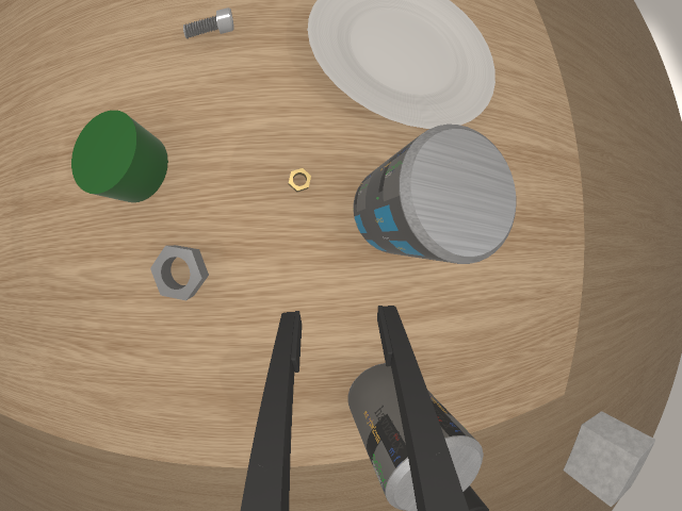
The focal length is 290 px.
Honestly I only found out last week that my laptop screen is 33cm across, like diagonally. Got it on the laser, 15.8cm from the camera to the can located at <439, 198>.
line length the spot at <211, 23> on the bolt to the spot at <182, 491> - 176.3cm.
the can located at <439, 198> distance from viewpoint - 15.8cm.
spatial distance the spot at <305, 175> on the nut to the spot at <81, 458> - 193.8cm.
